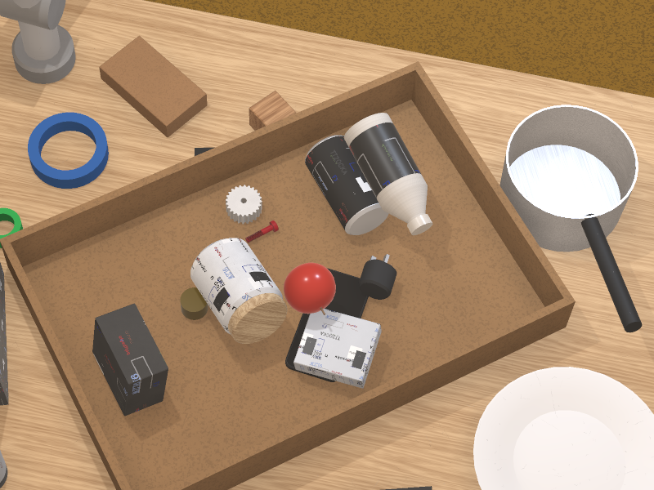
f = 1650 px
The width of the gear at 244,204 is 5 cm.
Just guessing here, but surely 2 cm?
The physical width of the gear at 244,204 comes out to 5 cm.
